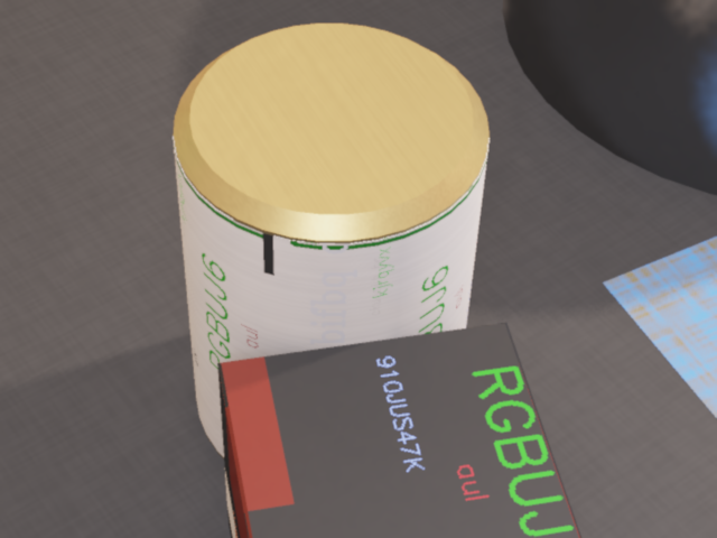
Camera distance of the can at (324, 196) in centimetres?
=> 33.1 cm
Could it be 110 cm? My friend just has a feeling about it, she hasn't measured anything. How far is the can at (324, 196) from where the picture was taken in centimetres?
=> 33.1 cm
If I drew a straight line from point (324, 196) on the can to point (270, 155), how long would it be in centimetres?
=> 1.8 cm
